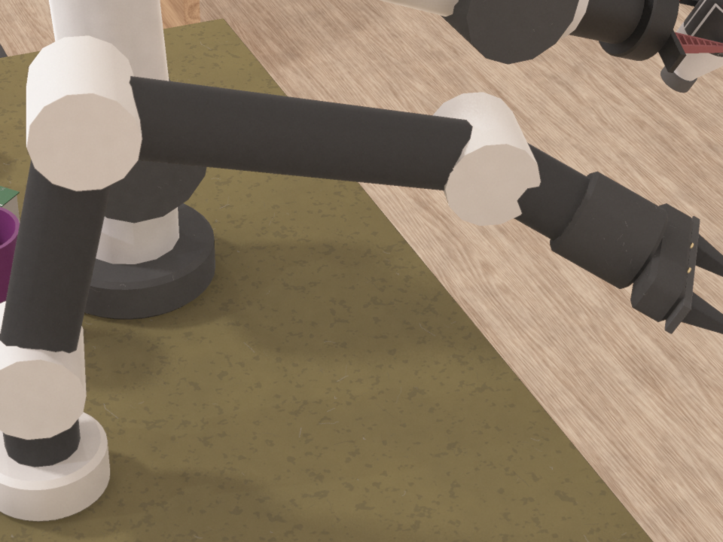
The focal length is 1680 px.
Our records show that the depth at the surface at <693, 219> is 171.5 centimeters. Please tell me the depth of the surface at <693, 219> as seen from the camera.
171.5 centimeters
